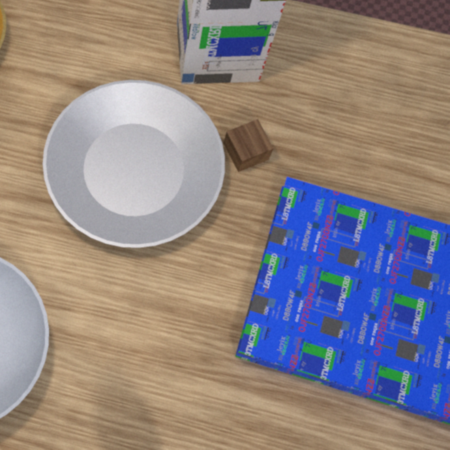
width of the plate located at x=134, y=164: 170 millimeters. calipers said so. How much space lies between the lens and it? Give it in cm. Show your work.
True size = 17.0 cm (as stated)
Edges: (43, 164), (224, 164)
Size in pixels = 224 - 43 = 181 px
Focal length ≈ 810 px
Distance from the camera = focal length · true size / size in pixels = 810 · 17.0 / 181 = 76.1 cm
